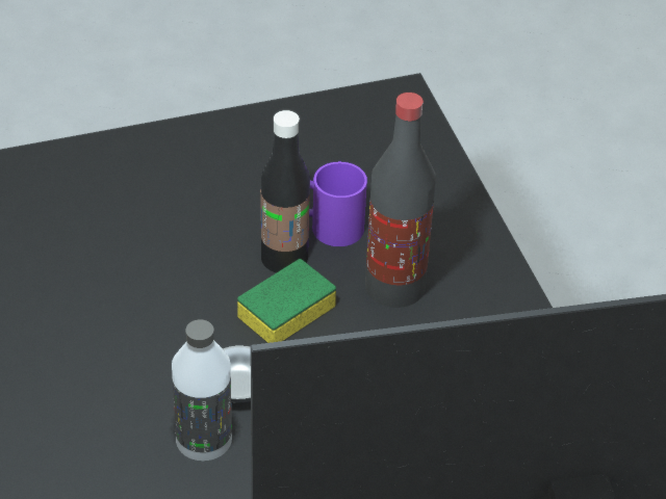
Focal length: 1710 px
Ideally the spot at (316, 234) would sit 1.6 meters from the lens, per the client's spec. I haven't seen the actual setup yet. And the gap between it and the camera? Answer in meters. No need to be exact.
2.2
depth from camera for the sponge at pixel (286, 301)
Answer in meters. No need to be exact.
2.1
